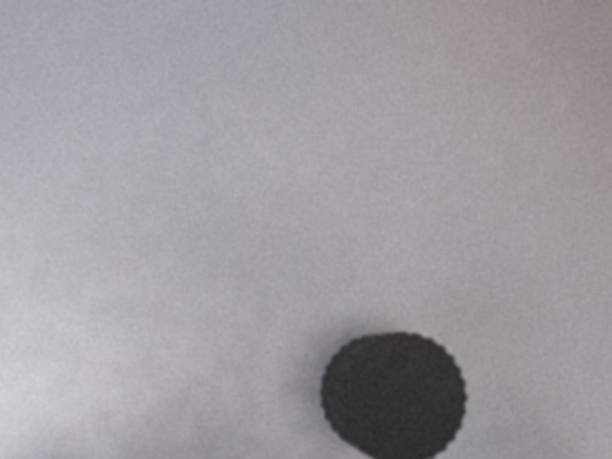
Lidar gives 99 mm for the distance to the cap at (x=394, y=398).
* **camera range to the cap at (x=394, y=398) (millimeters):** 99
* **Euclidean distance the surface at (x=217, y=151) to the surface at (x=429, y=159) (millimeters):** 31
